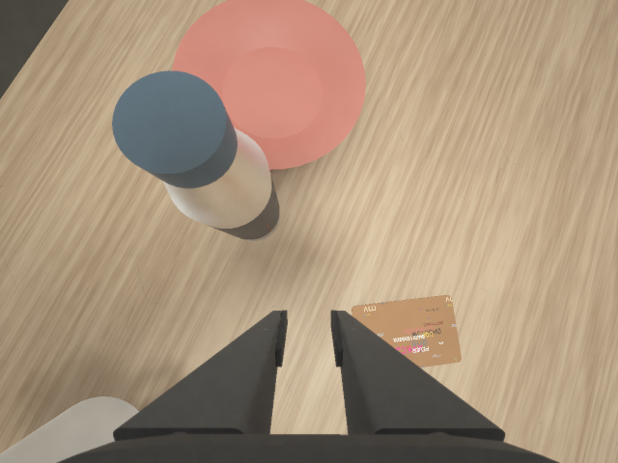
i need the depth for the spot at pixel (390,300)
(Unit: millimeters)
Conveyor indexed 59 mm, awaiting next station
196 mm

